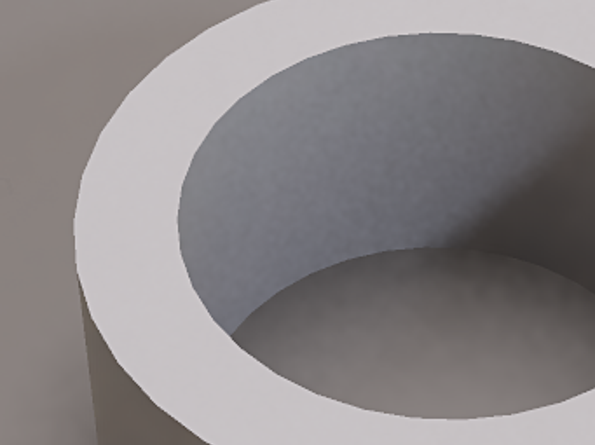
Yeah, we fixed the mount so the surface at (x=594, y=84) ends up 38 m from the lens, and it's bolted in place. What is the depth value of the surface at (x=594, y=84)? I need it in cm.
It looks closer to 37.5 centimetres, so I'd double-check that 38 m.
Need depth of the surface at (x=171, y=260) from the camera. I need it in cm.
34.7 centimetres, roughly.
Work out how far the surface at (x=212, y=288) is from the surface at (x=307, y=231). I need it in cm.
roughly 2.4 centimetres
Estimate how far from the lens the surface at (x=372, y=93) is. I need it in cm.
38.6 centimetres from the camera.
